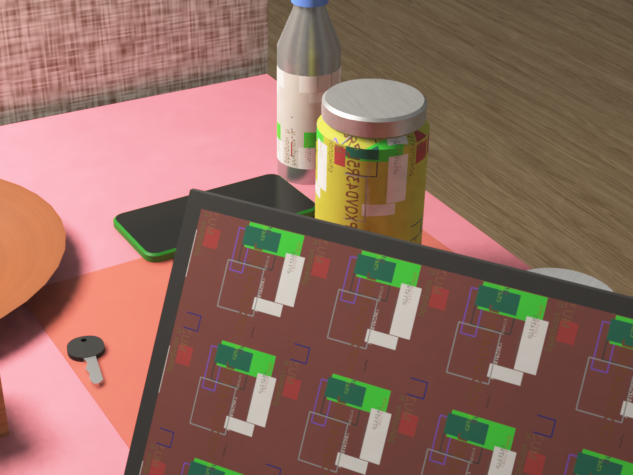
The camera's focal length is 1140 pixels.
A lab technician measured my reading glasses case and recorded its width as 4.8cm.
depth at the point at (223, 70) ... 117.9cm
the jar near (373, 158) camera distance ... 74.2cm
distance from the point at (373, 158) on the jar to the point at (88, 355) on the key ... 22.7cm
